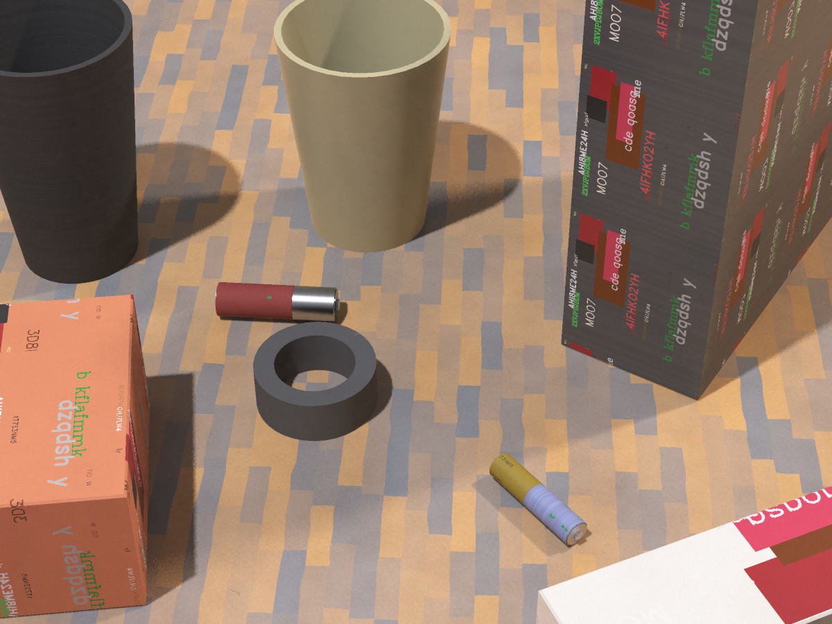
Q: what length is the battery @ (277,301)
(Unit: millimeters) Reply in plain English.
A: Looks like 52mm.
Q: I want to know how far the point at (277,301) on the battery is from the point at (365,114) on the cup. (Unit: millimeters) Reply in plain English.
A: Roughly 86mm.
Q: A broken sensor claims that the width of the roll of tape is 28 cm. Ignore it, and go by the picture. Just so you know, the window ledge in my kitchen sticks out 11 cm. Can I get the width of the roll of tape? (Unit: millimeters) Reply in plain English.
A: About 47mm.
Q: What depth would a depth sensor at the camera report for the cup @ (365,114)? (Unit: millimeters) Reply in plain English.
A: Depth: 665mm.
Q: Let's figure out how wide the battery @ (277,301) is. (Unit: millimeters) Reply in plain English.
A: Something like 14mm.
